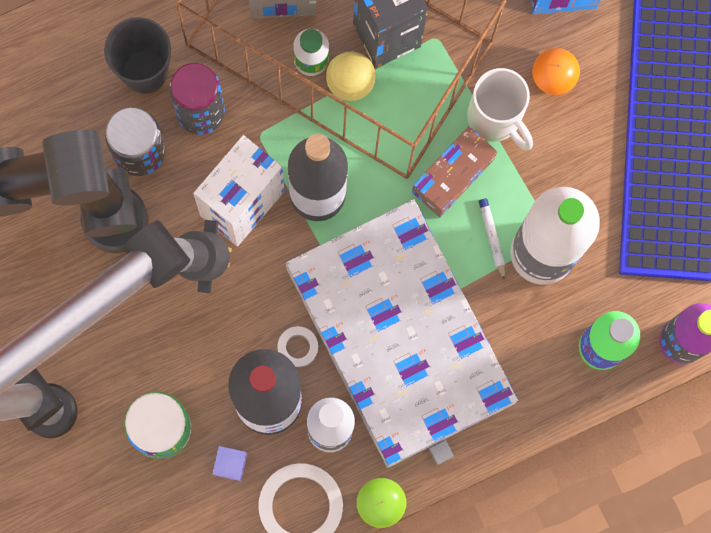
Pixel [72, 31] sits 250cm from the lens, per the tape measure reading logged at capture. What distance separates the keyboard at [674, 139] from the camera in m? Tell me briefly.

It's 2.48 metres away.

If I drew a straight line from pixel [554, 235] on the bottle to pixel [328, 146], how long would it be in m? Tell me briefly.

It comes to 0.27 metres.

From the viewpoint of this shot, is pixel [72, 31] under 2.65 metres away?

Yes

